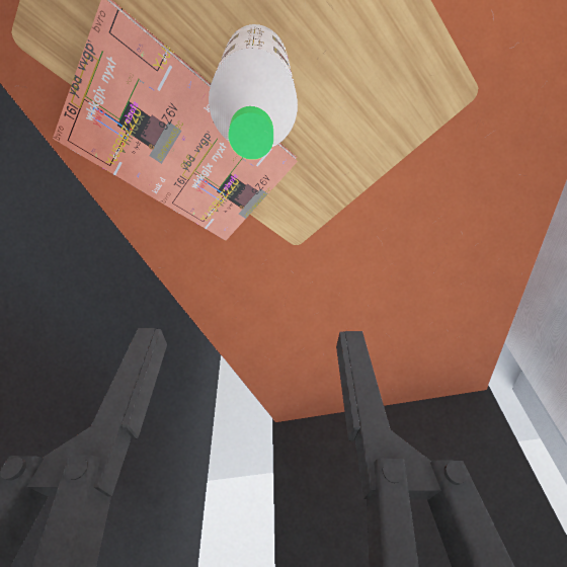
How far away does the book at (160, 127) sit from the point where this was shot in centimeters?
37.8cm.

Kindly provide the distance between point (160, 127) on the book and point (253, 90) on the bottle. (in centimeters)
20.8cm.

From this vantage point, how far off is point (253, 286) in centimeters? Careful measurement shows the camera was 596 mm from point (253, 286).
59.6cm.

